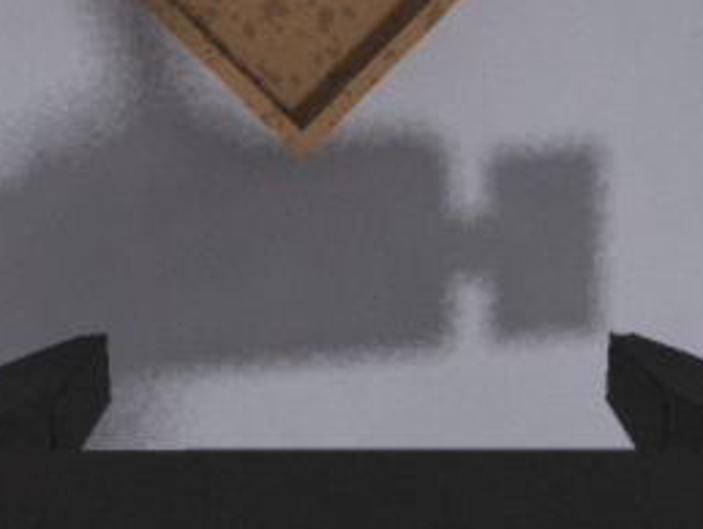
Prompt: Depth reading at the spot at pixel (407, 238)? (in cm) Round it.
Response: 21 centimetres

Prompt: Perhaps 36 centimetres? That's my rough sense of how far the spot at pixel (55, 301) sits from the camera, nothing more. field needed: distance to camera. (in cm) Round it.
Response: 20 centimetres

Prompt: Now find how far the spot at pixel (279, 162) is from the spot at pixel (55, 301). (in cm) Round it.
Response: 6 centimetres

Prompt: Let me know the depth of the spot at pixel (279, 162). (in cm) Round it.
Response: 20 centimetres

